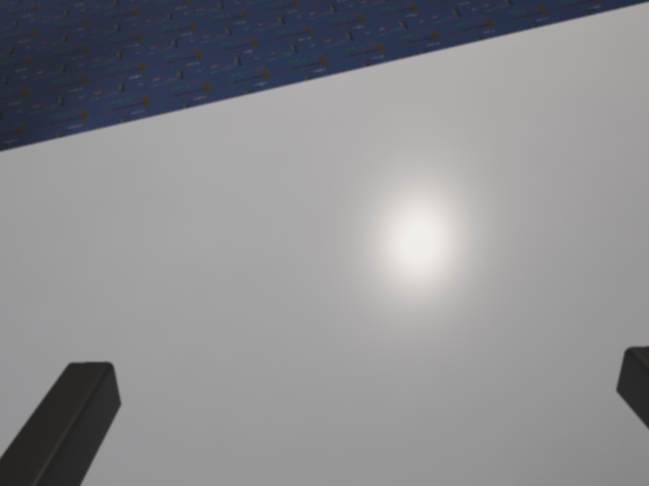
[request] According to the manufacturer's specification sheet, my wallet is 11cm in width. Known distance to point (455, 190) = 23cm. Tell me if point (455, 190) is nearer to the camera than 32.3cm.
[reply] Yes
